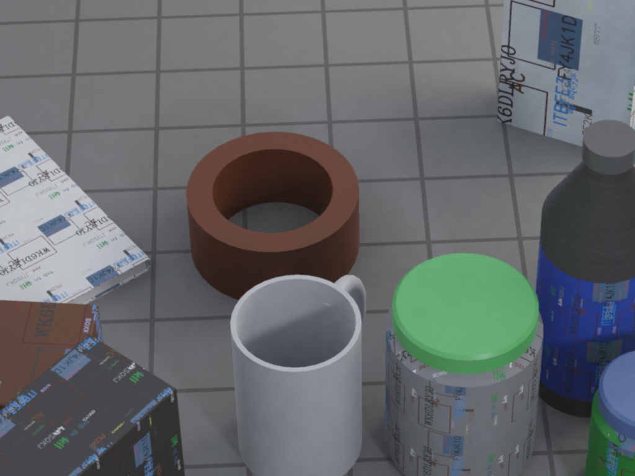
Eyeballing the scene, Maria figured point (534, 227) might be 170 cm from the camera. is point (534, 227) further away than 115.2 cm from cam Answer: Yes
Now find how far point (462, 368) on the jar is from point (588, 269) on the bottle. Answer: Estimated: 9.4 cm.
